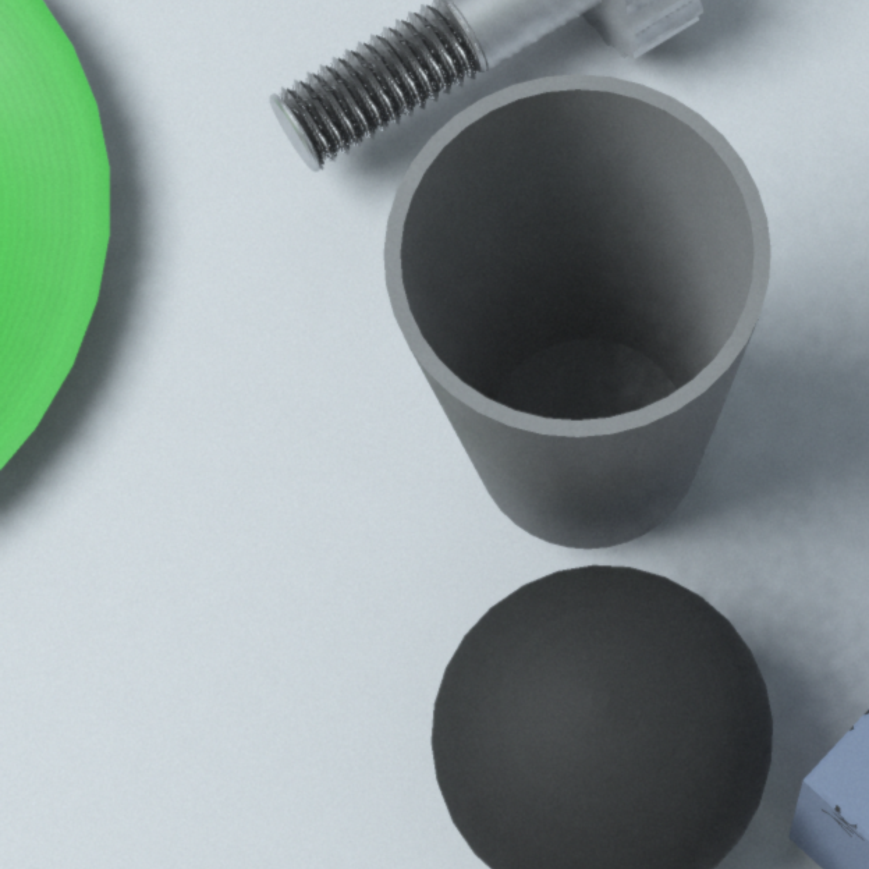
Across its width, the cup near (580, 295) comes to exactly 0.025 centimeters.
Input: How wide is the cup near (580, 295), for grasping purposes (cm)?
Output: I think there's been a mix-up: it looks like 6.8 centimeters, not 0.025 centimeters.
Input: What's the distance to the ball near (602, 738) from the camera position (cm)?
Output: 56.8 centimeters
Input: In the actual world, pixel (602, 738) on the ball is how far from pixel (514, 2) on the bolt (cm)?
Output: 17 centimeters
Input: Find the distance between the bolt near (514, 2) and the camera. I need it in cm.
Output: 65.7 centimeters
